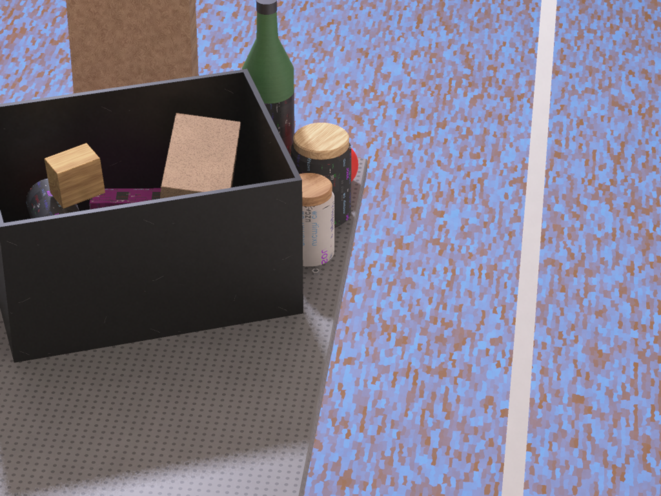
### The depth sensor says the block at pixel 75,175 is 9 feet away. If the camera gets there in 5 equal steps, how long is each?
1.8 feet

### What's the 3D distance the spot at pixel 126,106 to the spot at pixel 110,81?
about 5.4 feet

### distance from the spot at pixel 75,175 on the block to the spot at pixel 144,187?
about 0.8 feet

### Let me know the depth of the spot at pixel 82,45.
about 14.7 feet

